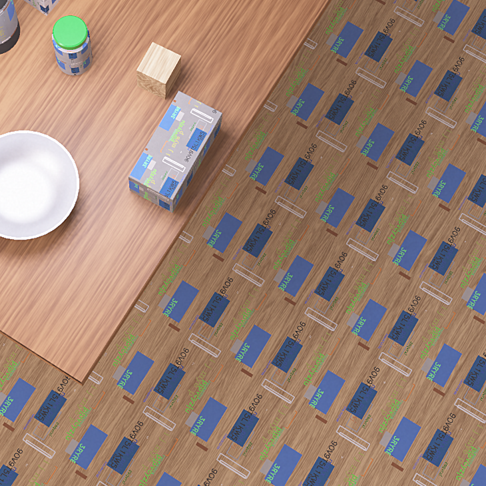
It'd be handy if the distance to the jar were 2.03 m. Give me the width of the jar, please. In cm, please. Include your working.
Depth ~ 202.3 cm
Edges: (54, 48), (90, 41)
Size in pixels = sqrt((90 - 54)**2 + (48 - 41)**2) = 37 px
Focal length ~ 1260 px
Physical size = depth * size in pixels / focal length = 202.3 * 37 / 1260 = 5.9 cm
